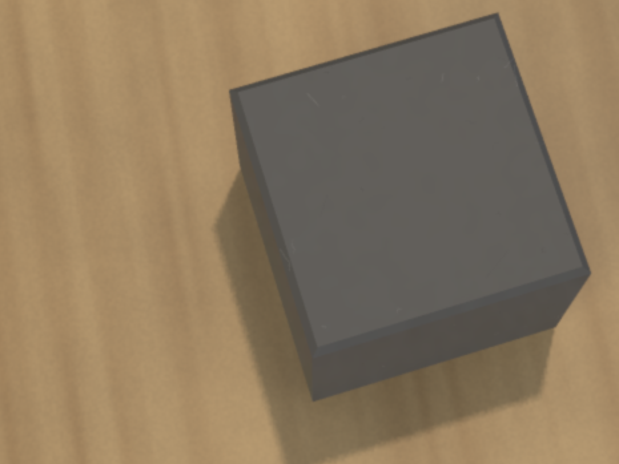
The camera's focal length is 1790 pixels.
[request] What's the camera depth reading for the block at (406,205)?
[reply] About 27.8 centimeters.
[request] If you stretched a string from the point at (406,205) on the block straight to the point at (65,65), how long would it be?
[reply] About 8.5 centimeters.
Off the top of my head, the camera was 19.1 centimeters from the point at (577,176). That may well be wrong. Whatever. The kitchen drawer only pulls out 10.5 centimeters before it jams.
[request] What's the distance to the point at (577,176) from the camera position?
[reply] About 32.6 centimeters.
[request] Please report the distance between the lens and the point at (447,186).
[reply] About 27.9 centimeters.
